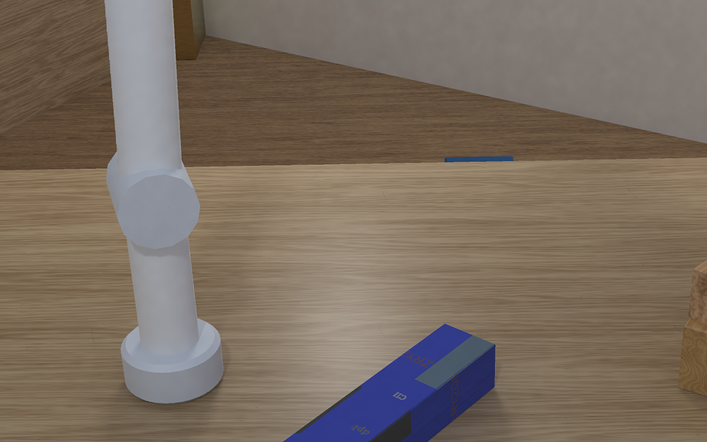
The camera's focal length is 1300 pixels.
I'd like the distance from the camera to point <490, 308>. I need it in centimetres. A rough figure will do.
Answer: Its depth is about 105 centimeters.
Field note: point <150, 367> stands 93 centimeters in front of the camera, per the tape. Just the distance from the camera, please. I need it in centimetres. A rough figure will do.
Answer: It's 93 centimeters.
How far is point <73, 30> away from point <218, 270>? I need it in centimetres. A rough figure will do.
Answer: 284 centimeters
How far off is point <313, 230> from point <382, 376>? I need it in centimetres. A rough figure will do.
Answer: Straight line: 29 centimeters.
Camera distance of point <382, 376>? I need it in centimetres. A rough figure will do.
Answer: The depth is 90 centimeters.
